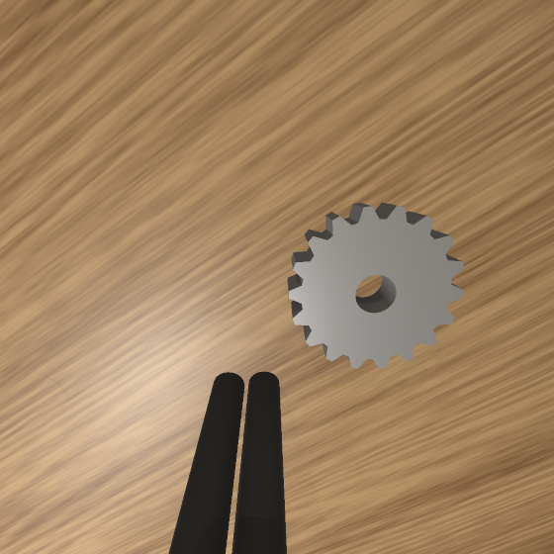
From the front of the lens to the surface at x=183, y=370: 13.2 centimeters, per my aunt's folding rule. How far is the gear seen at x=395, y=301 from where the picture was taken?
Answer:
approx. 10.5 centimeters
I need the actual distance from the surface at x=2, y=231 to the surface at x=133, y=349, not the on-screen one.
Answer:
approx. 6.5 centimeters
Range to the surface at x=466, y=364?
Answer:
approx. 13 centimeters
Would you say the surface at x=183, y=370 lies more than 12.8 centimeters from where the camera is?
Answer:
yes
